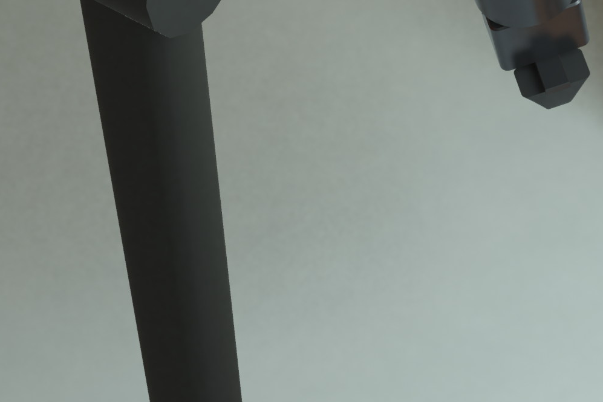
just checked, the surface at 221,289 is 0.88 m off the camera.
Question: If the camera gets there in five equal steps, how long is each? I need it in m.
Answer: 0.176 m

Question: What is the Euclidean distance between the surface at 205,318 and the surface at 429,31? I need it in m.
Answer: 0.772 m

